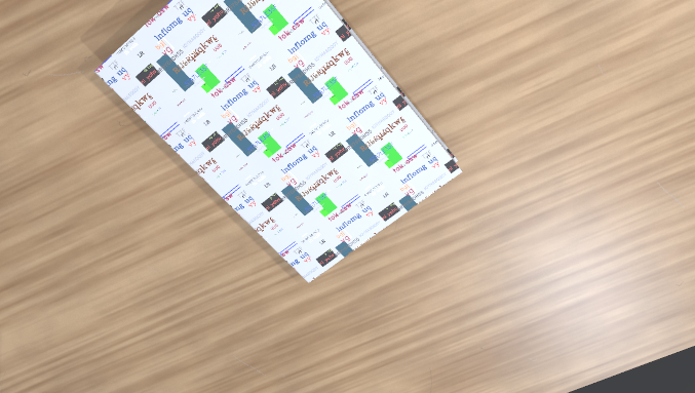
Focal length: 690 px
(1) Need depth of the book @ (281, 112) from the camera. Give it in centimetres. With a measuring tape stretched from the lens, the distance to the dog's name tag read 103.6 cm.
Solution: 43.6 cm
